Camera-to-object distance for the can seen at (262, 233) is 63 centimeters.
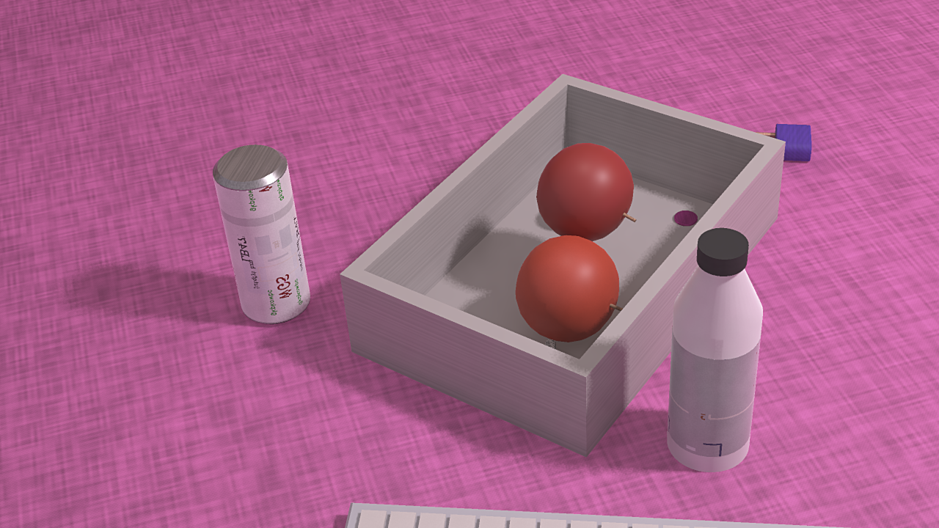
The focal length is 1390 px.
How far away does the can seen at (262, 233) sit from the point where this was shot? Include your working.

Distance ≈ 63.0 cm (from the question)
So the depth is 63.0 cm.
